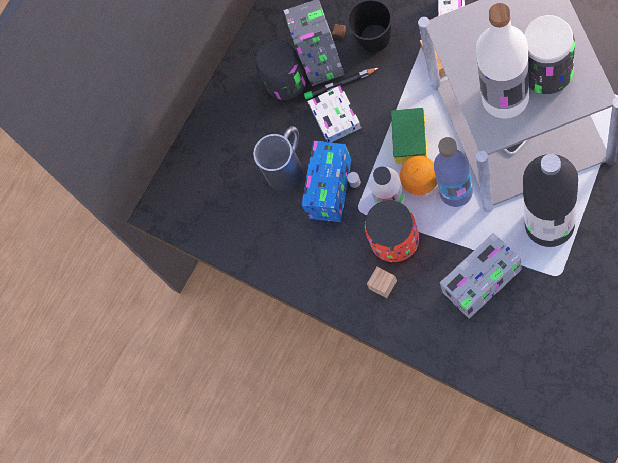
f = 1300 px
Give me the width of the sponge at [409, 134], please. Roughly 0.06 meters.
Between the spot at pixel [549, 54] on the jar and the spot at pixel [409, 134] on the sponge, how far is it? Roughly 0.43 meters.
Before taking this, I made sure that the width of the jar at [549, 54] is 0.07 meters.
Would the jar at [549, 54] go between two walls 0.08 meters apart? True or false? True.
